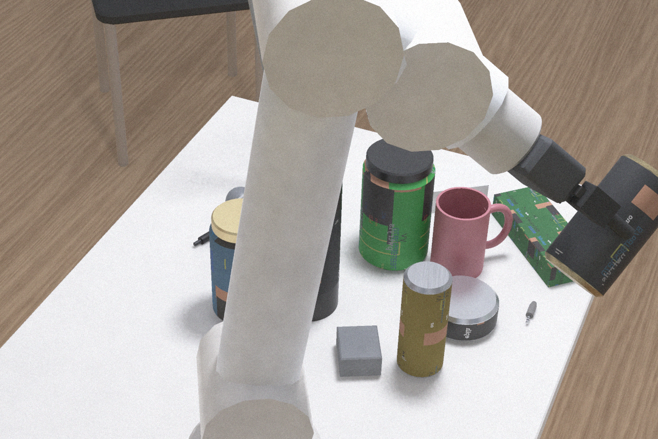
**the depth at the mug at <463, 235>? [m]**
1.475

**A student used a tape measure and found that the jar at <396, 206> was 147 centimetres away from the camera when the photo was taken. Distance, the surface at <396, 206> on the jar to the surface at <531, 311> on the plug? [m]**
0.205

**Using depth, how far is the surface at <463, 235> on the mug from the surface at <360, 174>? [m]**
0.263

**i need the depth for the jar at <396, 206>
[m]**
1.47

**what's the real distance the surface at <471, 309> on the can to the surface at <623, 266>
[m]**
0.337

